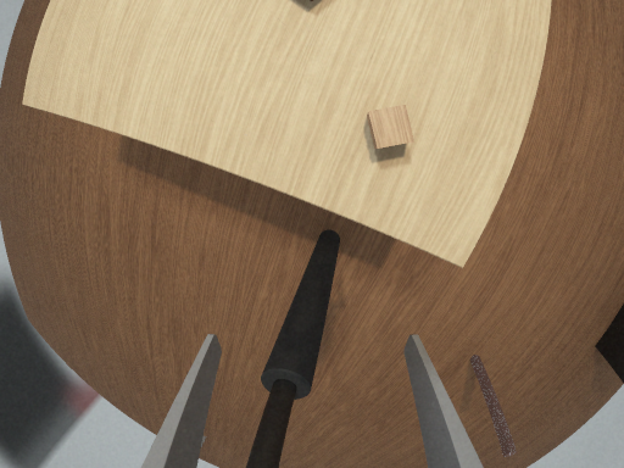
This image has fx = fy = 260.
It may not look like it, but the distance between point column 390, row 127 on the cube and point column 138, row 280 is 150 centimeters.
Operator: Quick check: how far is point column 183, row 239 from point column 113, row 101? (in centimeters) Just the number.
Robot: 87.9
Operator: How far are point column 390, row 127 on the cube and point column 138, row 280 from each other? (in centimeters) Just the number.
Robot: 150
